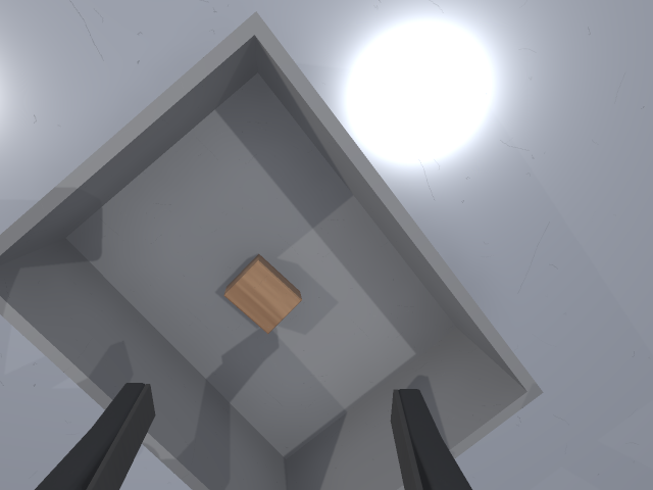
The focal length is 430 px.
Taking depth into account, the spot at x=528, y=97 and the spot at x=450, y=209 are 2.9 in apart.
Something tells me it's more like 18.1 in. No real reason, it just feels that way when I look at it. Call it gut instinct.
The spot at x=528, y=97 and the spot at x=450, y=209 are 2.9 in apart.
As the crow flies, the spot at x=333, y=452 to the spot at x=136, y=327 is 5.2 in.
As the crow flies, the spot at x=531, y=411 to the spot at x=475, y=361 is 3.7 in.
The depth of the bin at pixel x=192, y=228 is 9.1 in.
